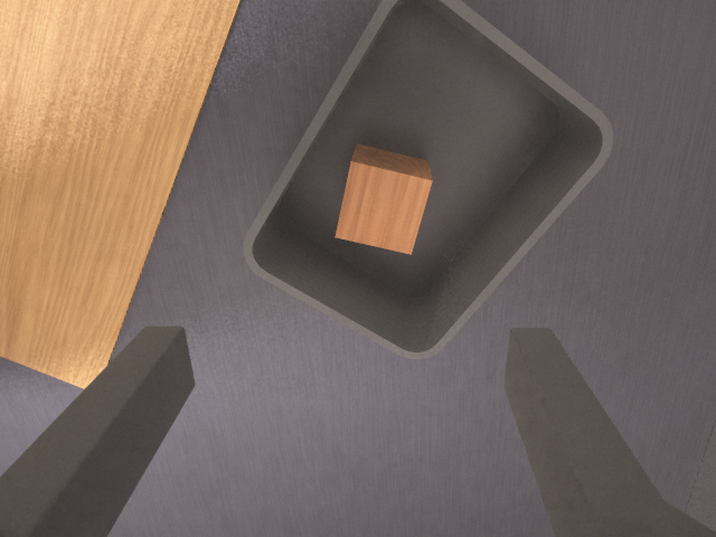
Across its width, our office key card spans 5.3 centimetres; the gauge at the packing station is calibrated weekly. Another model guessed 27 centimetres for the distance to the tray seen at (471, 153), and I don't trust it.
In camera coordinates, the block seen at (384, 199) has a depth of 18.8 centimetres.
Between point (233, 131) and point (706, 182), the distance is 21.1 centimetres.
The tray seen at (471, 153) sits 20.9 centimetres from the camera.
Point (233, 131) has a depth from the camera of 21.5 centimetres.
